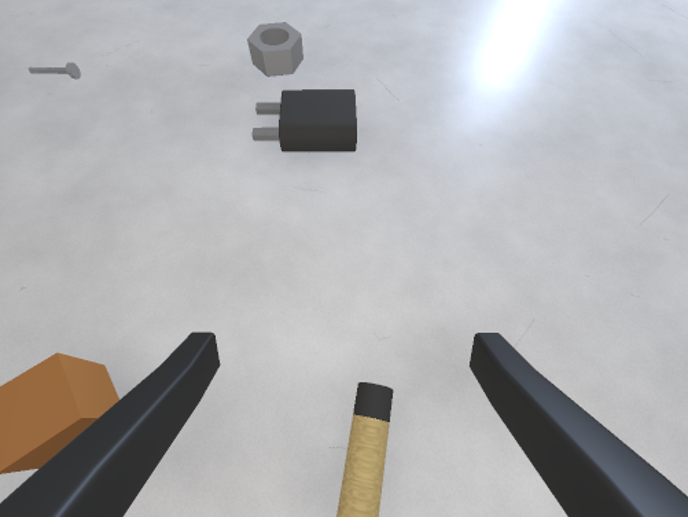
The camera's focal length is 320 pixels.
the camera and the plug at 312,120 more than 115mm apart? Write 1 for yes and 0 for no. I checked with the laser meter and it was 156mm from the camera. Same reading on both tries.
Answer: 1
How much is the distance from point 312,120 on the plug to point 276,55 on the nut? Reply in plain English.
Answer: In the real scene, point 312,120 on the plug and point 276,55 on the nut are separated by 62mm, point to point.
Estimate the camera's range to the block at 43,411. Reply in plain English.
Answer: Along the camera's viewing axis, the block at 43,411 is 87mm out.
